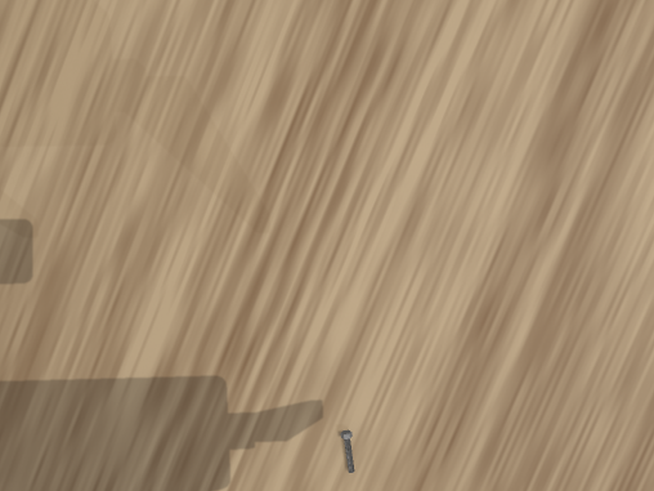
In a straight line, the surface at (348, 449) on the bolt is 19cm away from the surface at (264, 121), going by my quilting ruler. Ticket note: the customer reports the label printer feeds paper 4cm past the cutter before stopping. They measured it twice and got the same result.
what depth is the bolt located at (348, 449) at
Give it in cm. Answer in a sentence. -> The camera is 30.4 cm from the bolt located at (348, 449).
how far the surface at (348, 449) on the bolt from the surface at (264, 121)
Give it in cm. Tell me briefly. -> 19 cm
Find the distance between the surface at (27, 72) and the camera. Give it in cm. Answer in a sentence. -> It's 28.8 cm away.
